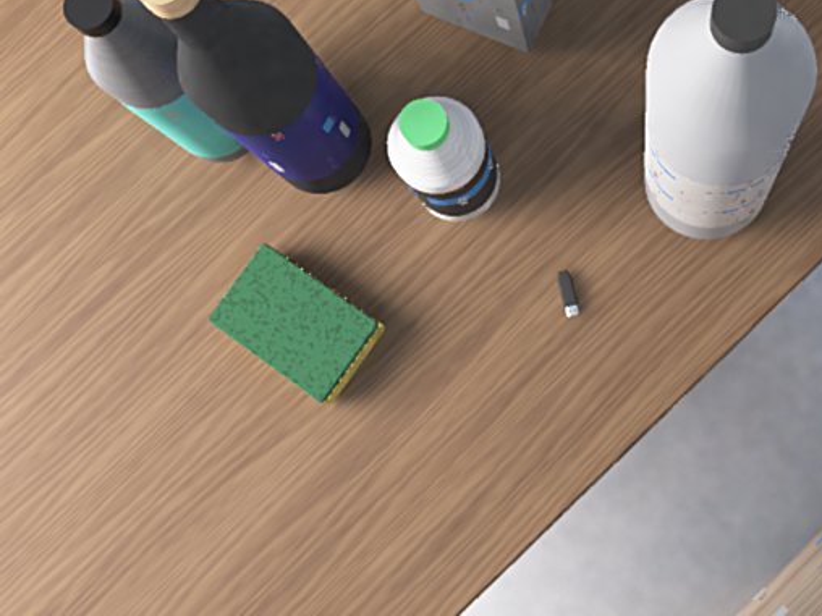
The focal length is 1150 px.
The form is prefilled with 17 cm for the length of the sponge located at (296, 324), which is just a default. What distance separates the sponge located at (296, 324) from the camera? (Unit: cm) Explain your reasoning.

True size ≈ 10.9 cm
Endpoints: (235, 279), (357, 368)
Size in pixels = √((357 - 235)² + (368 - 279)²) = 151 px
Distance = focal length × true size / size in pixels = 1150 × 10.9 / 151 = 83.0 cm
